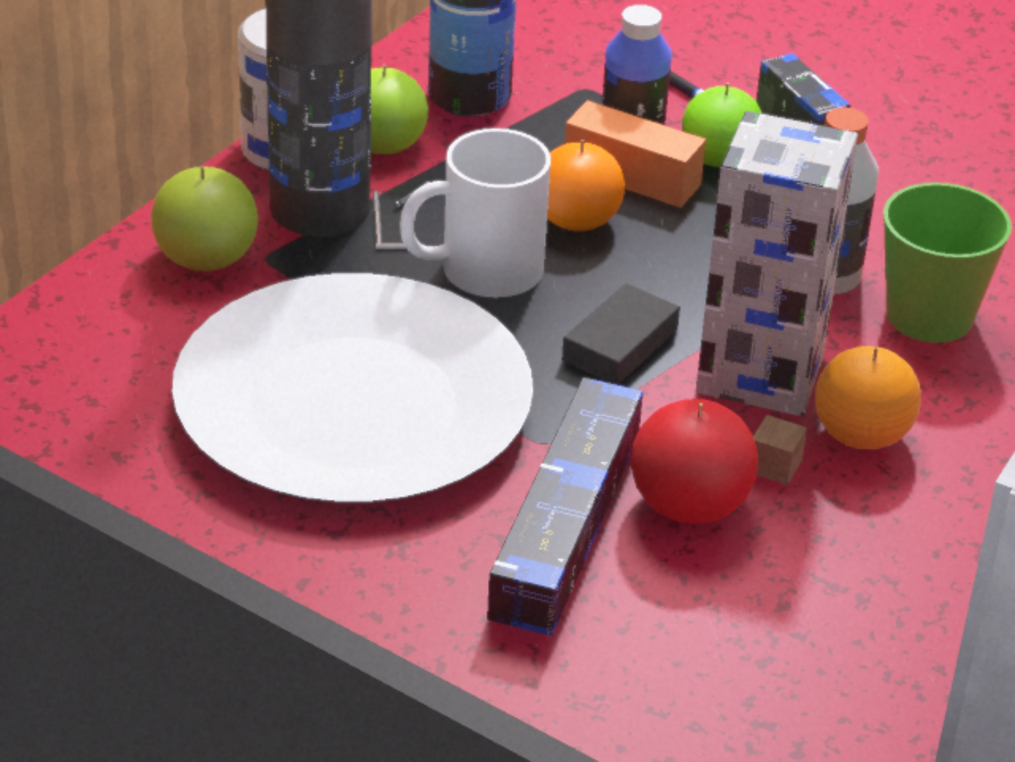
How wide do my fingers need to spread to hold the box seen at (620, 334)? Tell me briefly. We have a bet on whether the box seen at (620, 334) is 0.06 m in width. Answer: The span of the box seen at (620, 334) from edge to edge is 0.05 m.
